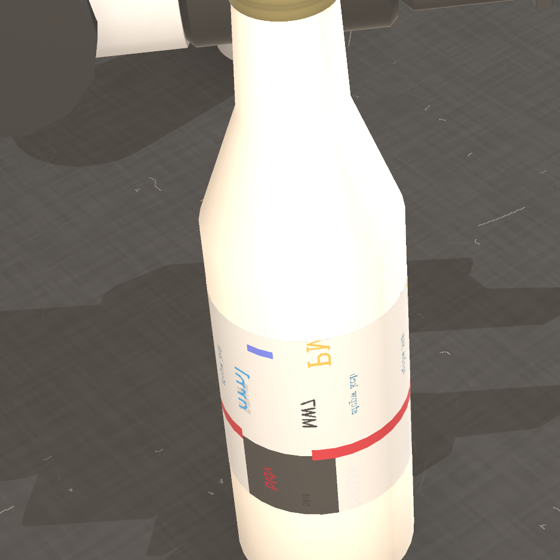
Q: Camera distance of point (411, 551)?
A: Approximately 607 millimeters
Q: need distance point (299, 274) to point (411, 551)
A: Approximately 144 millimeters
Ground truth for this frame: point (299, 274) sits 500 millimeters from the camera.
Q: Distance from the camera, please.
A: 500 millimeters
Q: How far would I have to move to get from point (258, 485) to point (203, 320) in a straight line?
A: Approximately 138 millimeters
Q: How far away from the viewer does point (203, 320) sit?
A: Approximately 694 millimeters
